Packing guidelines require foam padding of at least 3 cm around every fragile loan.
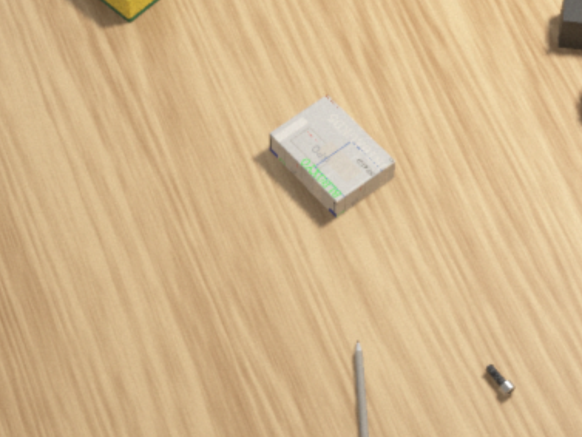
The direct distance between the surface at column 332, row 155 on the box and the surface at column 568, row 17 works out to 26 cm.
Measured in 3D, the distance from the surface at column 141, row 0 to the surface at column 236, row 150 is 18 cm.
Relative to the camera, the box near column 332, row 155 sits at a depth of 163 cm.
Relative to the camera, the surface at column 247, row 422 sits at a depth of 152 cm.
